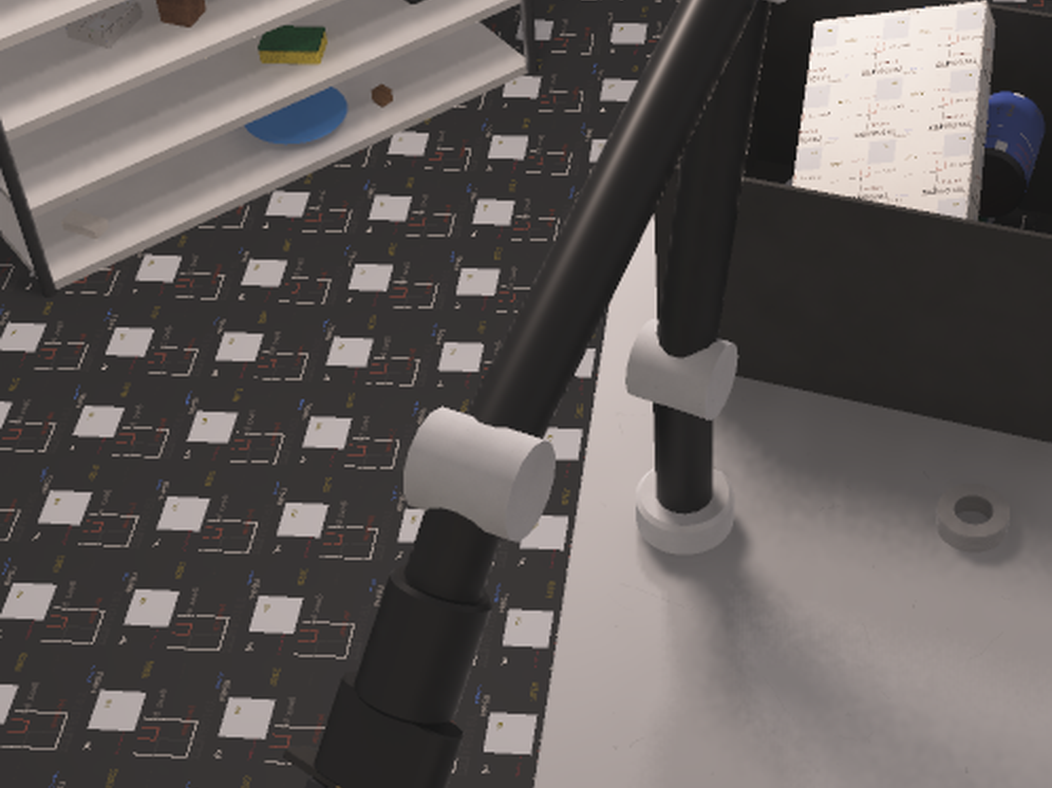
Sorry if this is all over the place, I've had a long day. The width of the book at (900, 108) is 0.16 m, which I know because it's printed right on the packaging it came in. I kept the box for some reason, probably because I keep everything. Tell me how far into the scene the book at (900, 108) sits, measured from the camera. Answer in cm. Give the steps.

True size ~ 16.0 cm (from the question)
Edge pixels: (808, 87), (988, 111)
Apparent size = sqrt((988 - 808)**2 + (111 - 87)**2) = 182 px
Focal length ~ 2000 px
Depth = focal length * true size / apparent size = 2000 * 16.0 / 182 = 175.8 cm
